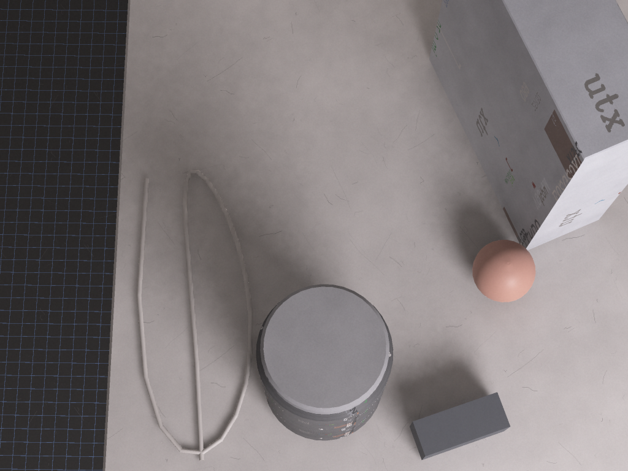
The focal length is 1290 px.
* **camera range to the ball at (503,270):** 85.9 cm
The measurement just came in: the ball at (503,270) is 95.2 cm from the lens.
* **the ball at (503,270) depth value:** 95.2 cm
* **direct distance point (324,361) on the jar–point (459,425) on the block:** 16.1 cm
